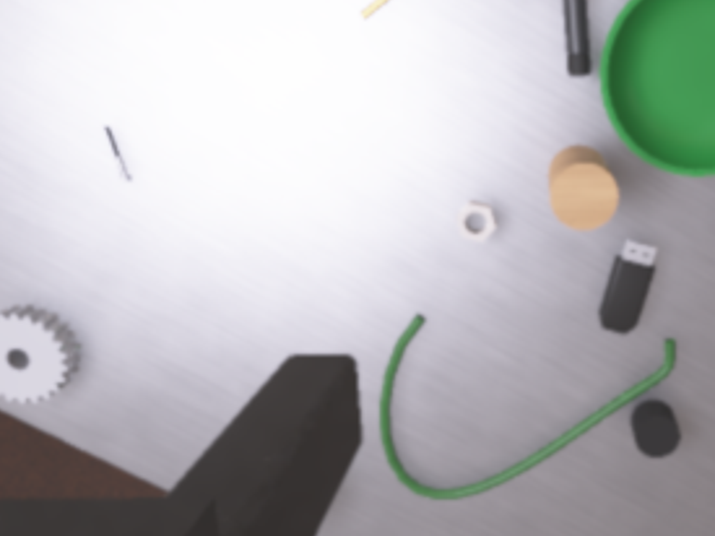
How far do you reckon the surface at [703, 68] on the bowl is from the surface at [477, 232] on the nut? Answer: 0.123 m.
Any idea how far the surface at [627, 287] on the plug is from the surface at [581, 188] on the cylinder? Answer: 0.071 m.
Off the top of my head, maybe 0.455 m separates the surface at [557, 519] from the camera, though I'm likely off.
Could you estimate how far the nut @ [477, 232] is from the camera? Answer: 0.397 m.
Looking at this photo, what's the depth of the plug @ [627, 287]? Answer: 0.387 m.
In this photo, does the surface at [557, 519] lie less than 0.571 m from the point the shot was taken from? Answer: Yep.
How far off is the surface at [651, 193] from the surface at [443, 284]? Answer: 0.106 m.
